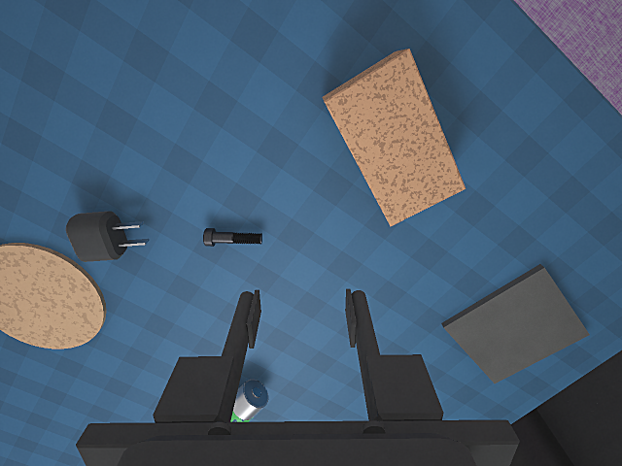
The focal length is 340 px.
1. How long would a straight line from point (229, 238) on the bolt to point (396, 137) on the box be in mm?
Around 123 millimetres, point to point.
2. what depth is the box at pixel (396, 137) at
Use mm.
It's 177 millimetres away.
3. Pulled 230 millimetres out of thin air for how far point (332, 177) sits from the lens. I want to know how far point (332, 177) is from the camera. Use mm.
219 millimetres, roughly.
